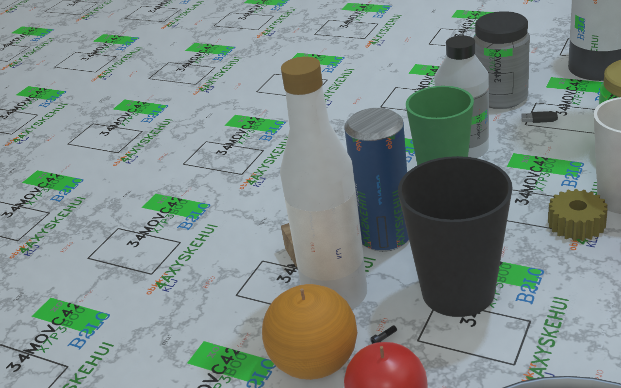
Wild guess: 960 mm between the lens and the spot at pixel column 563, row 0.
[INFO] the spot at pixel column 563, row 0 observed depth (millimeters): 1197
